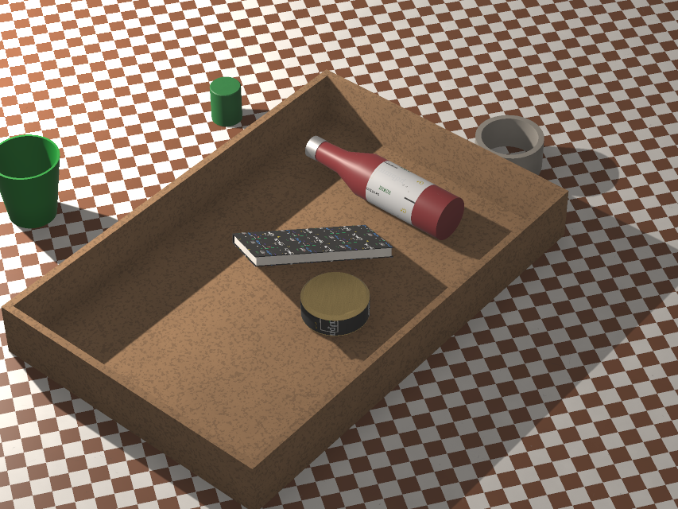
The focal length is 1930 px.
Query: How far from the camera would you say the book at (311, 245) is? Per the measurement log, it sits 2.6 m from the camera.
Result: 2.6 m
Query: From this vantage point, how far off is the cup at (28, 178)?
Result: 2.7 m
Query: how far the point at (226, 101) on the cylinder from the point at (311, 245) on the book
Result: 0.4 m
